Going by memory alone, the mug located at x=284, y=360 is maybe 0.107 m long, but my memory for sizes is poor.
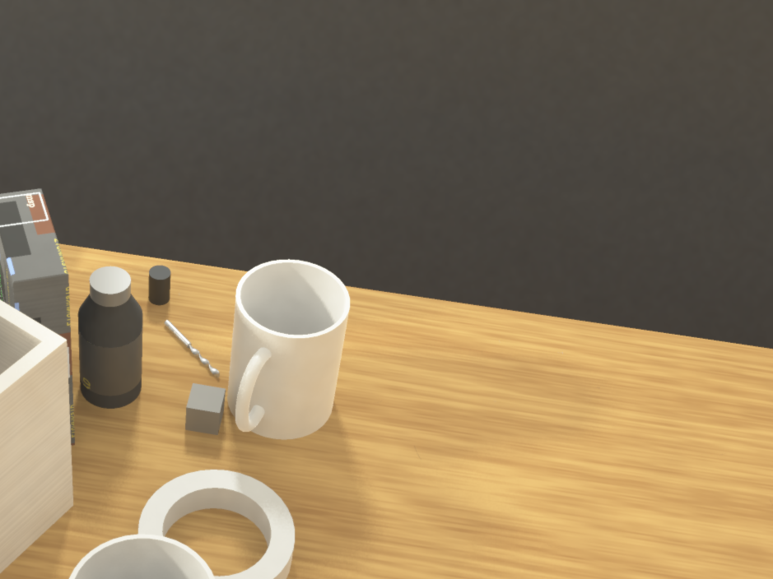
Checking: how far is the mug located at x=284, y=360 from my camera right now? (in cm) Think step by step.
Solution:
Actual size ~ 13.7 cm
Edge pixels: (280, 438), (296, 260)
Apparent size = sqrt((296 - 280)**2 + (438 - 260)**2) = 179 px
Focal length ~ 1290 px
Depth = focal length * actual size / apparent size = 1290 * 13.7 / 179 = 98.7 cm
